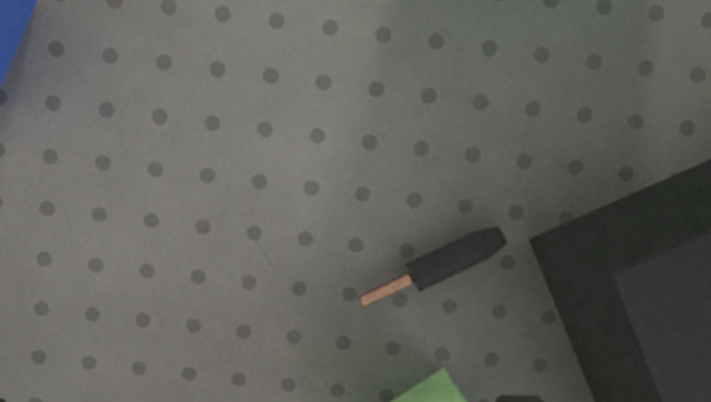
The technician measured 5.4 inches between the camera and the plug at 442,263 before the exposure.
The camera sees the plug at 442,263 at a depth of 5.4 inches.
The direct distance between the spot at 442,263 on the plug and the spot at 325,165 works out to 1.6 inches.
